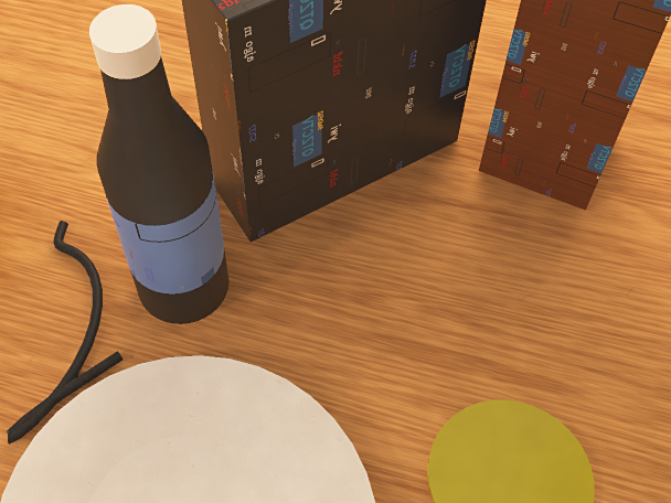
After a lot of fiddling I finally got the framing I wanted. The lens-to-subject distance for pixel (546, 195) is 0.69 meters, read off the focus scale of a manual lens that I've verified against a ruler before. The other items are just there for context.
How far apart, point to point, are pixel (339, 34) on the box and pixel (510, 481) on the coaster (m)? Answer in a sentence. The distance from pixel (339, 34) on the box to pixel (510, 481) on the coaster is 0.285 meters.
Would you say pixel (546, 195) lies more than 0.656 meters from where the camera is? Yep.
